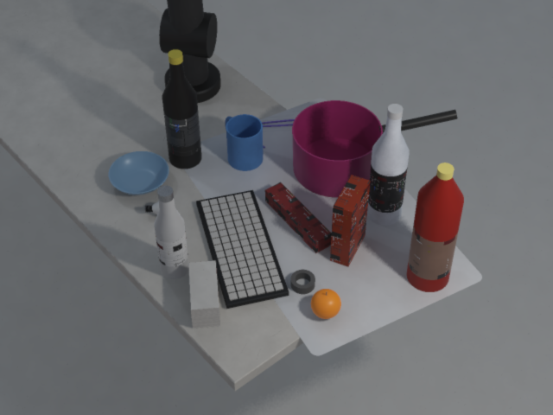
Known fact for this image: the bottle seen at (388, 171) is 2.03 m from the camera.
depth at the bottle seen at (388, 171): 2.03 m
